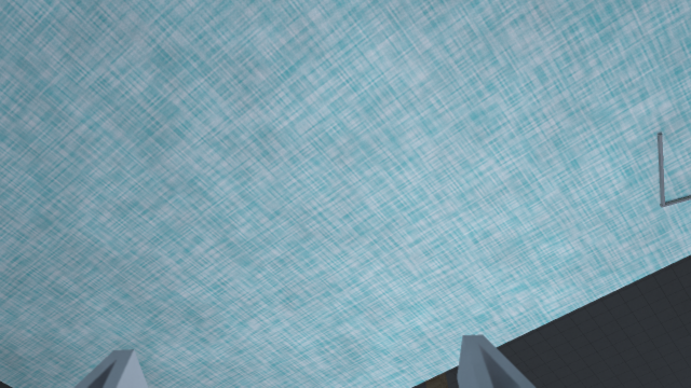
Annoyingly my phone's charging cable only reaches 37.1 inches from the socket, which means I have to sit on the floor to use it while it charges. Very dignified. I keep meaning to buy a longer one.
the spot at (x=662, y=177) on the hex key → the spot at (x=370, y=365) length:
13.6 inches
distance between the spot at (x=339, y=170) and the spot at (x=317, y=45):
4.2 inches
